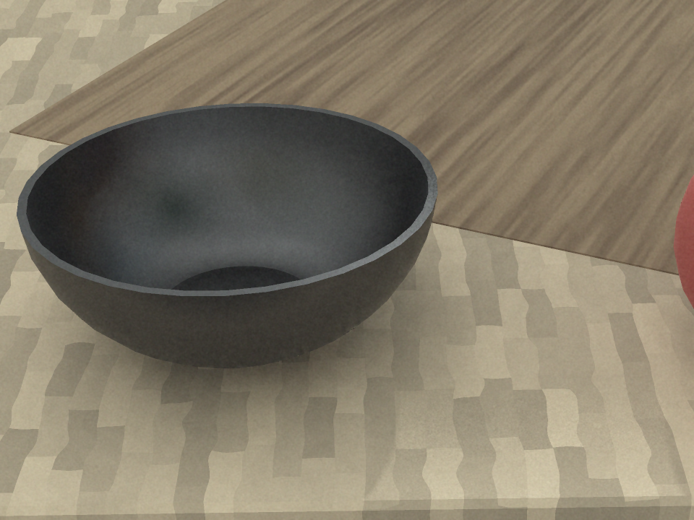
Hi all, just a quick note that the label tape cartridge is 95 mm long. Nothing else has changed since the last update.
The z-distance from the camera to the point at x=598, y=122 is 607 mm.
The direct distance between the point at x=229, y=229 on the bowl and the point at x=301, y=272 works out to 35 mm.
